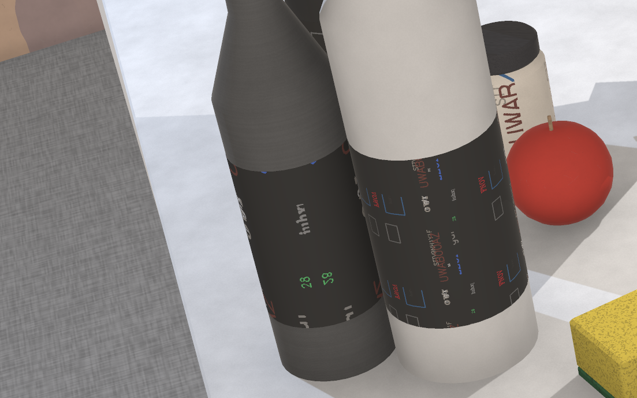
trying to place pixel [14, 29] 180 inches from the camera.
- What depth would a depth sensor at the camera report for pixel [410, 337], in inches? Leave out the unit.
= 47
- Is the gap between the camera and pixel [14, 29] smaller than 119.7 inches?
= No
